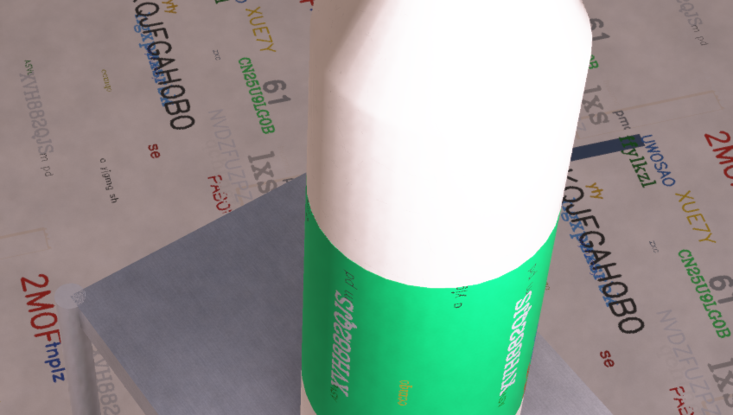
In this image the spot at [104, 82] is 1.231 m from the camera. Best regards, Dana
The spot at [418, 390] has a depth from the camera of 0.52 m.
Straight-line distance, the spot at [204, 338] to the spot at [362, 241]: 0.148 m.
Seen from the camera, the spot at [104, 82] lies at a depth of 1.231 m.
